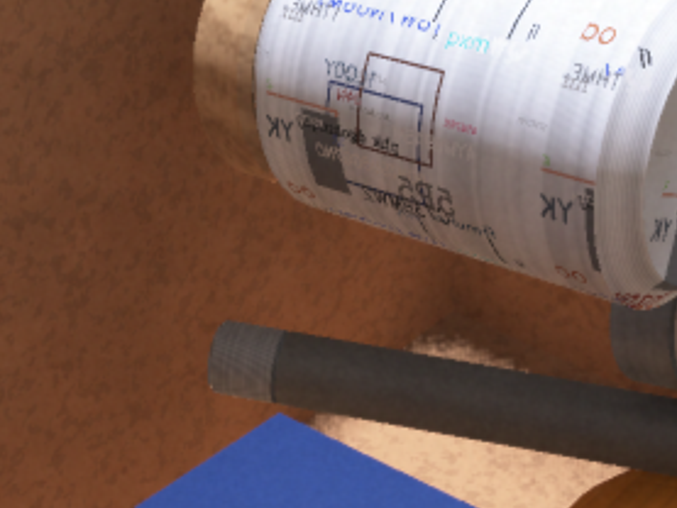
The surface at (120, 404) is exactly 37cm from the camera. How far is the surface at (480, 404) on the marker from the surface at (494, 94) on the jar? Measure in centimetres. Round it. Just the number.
7
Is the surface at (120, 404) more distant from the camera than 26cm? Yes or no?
Yes
